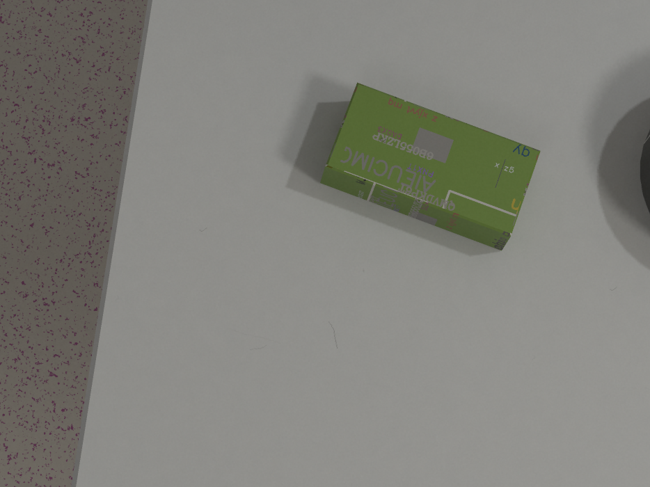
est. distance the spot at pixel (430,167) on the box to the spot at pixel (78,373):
96 centimeters
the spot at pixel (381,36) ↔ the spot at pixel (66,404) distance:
93 centimeters
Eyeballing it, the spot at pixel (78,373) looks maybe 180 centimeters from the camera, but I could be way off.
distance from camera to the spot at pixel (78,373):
178 centimeters
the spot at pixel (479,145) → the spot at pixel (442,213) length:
3 centimeters
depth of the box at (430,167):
87 centimeters
